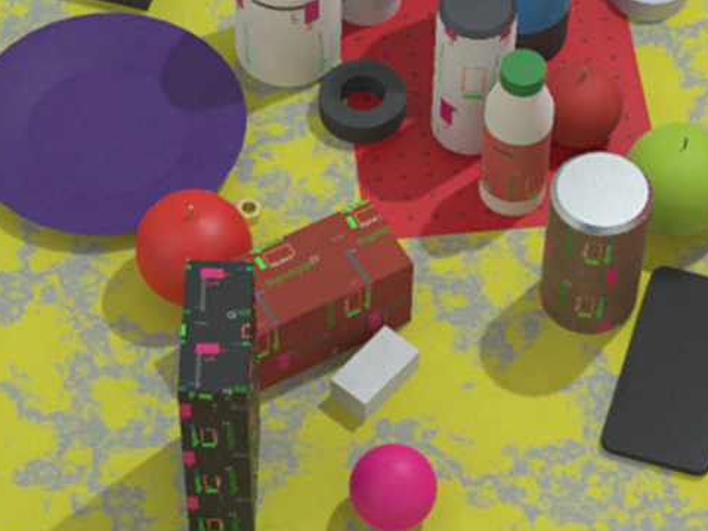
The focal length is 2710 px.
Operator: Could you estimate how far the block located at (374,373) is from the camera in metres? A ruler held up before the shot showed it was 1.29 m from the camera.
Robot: 1.29
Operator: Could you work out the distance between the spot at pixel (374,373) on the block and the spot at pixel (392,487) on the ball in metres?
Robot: 0.08
